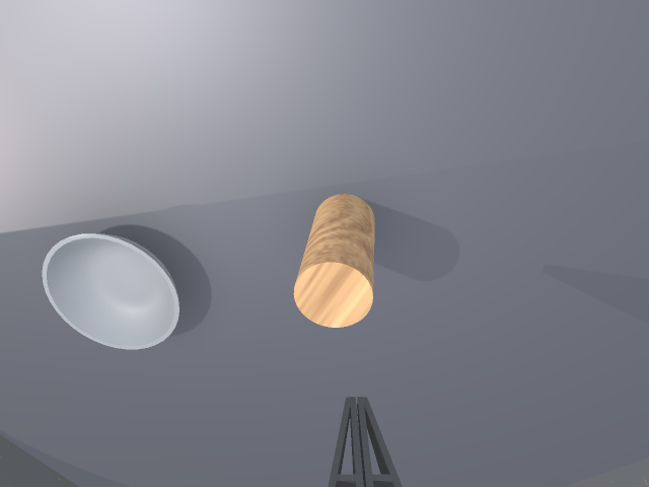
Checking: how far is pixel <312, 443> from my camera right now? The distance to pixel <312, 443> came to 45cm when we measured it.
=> 45cm.
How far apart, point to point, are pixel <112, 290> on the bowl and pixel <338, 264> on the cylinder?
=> About 23.2cm.
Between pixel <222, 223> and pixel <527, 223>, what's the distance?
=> About 21.9cm.
